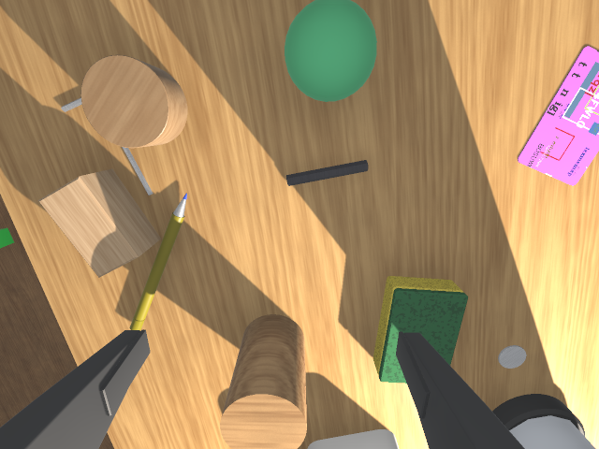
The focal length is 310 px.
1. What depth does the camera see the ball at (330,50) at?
16.9 cm.
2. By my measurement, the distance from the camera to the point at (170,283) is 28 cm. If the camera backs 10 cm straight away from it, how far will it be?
38 cm.
